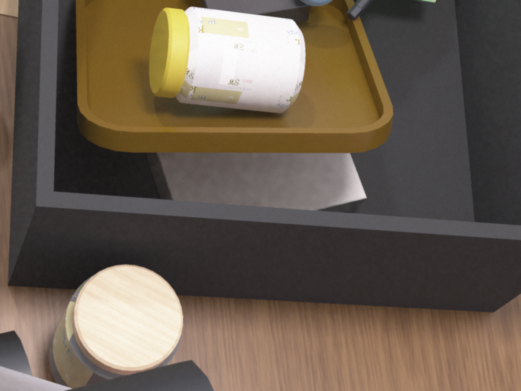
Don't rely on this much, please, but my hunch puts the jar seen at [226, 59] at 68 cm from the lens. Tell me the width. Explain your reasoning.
Depth ≈ 100.1 cm
Endpoints: (221, 107), (233, 12)
Size in the image = √((233 − 221)² + (107 − 12)²) = 96 px
Focal length ≈ 1410 px
Actual size = depth × size in the image / focal length = 100.1 × 96 / 1410 = 6.8 cm
